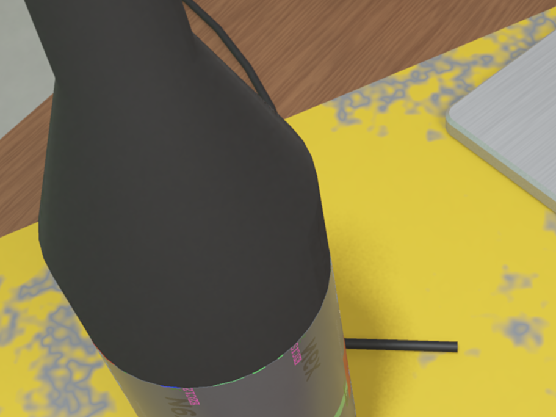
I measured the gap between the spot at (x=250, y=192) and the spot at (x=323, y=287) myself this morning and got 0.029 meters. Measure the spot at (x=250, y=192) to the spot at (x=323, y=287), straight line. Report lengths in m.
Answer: 0.029 meters
